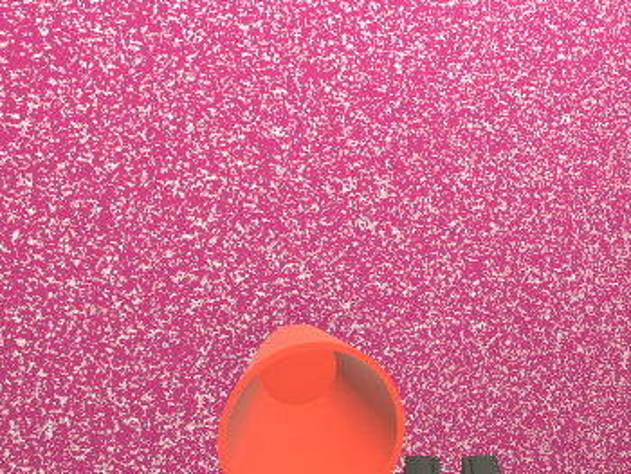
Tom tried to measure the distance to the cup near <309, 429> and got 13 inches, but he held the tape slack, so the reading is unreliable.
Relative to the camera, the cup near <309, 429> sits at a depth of 11 inches.
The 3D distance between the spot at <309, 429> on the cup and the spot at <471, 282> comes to 5 inches.
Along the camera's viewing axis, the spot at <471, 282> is 13 inches out.
